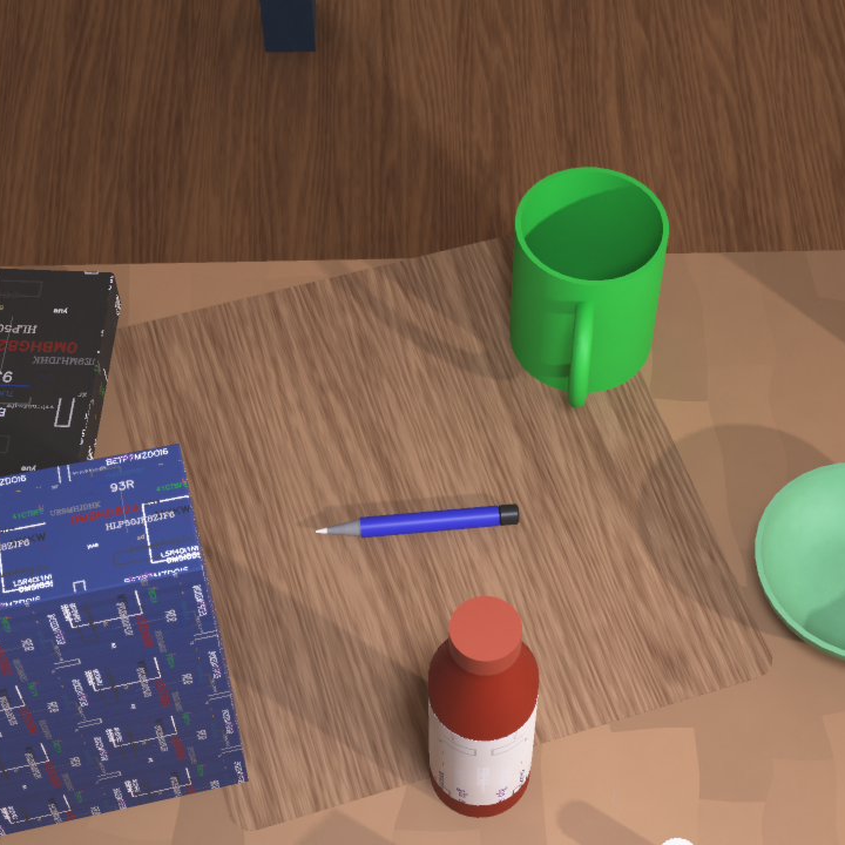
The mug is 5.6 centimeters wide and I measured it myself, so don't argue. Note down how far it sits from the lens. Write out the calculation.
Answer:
Real size = 5.6 cm (as stated)
Edge pixels: (512, 284), (658, 291)
Size in pixels = √((658 − 512)² + (291 − 284)²) = 146 px
Focal length ≈ 1820 px
Distance = focal length × real size / size in pixels = 1820 × 5.6 / 146 = 69.8 cm
